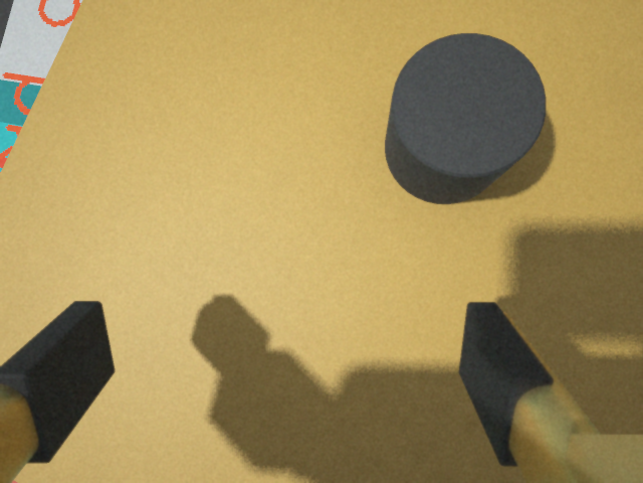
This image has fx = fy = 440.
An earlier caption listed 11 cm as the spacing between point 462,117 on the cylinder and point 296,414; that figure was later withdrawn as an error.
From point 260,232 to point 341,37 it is 7 cm.
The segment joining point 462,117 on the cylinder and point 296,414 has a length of 10 cm.
